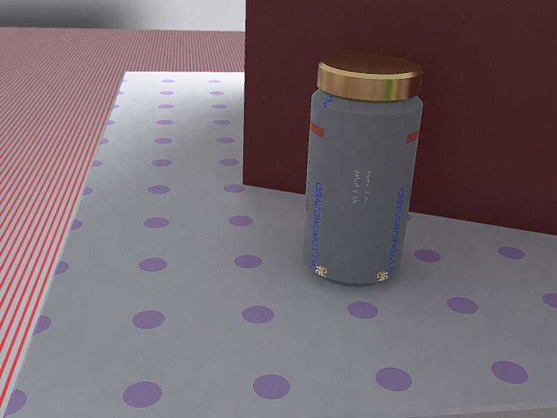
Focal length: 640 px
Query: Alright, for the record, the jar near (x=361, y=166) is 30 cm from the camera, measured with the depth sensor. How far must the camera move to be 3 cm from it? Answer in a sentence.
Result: That would be 27 cm.
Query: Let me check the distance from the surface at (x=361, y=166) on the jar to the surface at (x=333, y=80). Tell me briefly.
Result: 4.2 cm
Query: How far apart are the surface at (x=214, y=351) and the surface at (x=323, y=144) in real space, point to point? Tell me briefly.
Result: 10.9 cm
